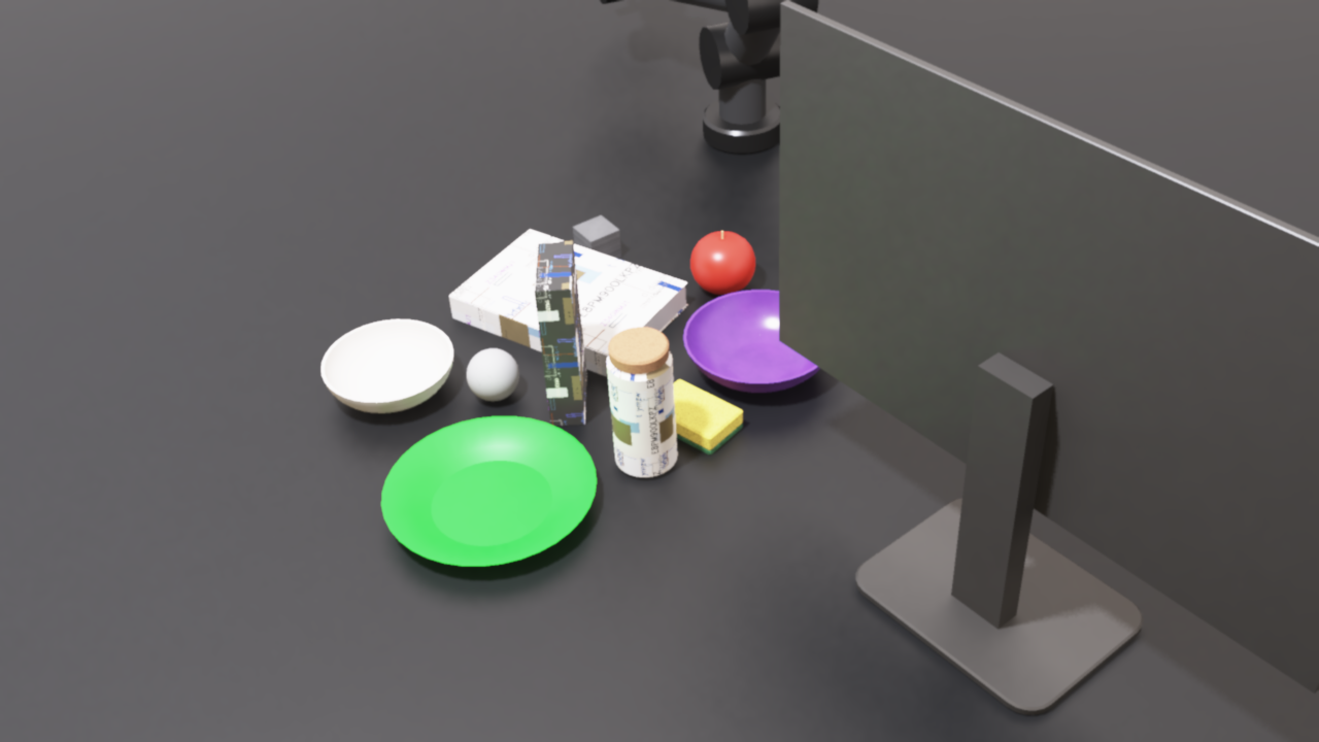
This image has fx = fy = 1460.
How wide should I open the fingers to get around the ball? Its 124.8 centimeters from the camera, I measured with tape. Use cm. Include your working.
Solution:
Distance = 124.8 cm (from the question)
Opposite edges: (467, 374), (518, 374)
Apparent size = 518 - 467 = 51 px
True size = distance * apparent size / focal length = 124.8 * 51 / 1460 = 4.4 cm
